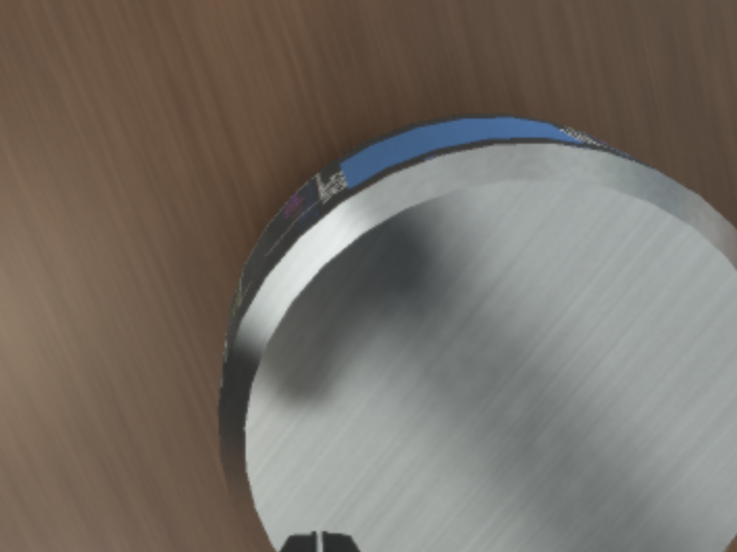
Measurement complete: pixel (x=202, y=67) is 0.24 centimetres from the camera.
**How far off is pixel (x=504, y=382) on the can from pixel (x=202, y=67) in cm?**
About 6.9 centimetres

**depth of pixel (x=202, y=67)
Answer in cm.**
It looks closer to 14.7 centimetres, so I'd double-check that 0.24 centimetres.

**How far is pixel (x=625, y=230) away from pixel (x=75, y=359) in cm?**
About 9.5 centimetres

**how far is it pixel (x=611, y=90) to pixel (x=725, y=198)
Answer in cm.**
About 2.9 centimetres

